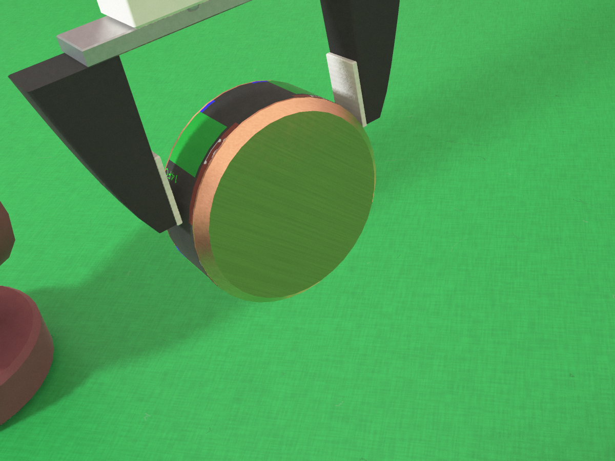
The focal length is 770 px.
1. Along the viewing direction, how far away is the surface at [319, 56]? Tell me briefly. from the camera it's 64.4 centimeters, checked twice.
Based on your figure, 64.4 centimeters.
